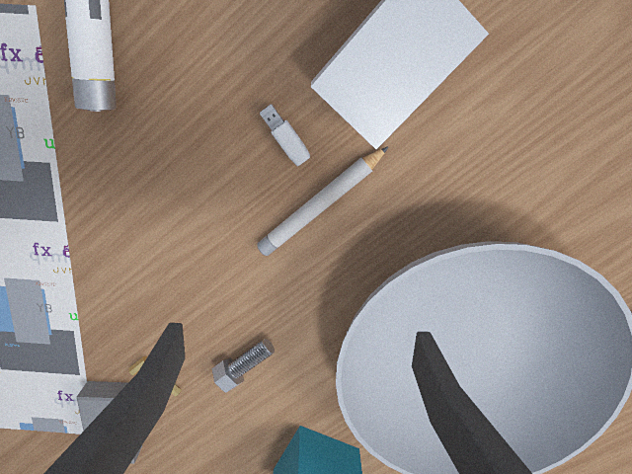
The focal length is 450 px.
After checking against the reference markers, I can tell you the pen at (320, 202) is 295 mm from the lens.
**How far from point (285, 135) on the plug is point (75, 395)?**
280 mm

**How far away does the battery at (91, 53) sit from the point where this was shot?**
250 mm

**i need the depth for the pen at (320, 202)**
295 mm

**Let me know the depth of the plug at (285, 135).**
278 mm

